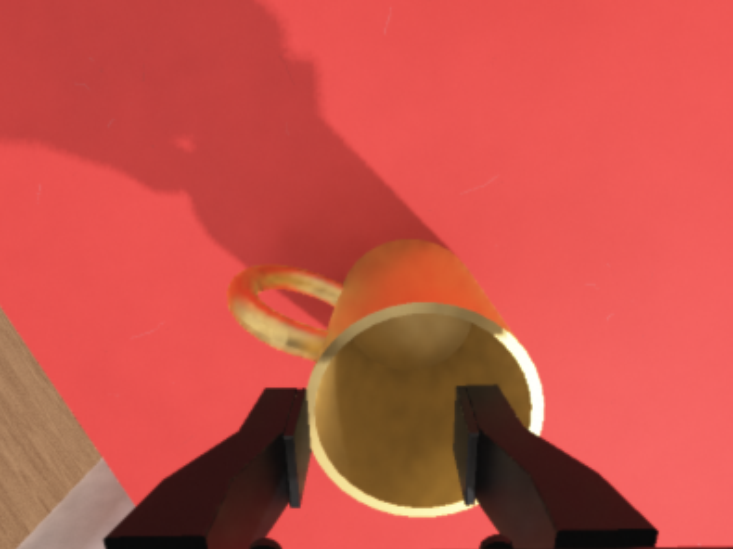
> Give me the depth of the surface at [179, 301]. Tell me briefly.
The surface at [179, 301] sits about 23.6 cm away.
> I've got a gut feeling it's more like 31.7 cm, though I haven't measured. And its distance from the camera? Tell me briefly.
It's roughly 23.6 cm from the lens.
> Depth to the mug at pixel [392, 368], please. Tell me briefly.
It's about 23.5 cm away.
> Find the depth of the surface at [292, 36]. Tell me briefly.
Estimated at 20.7 cm.
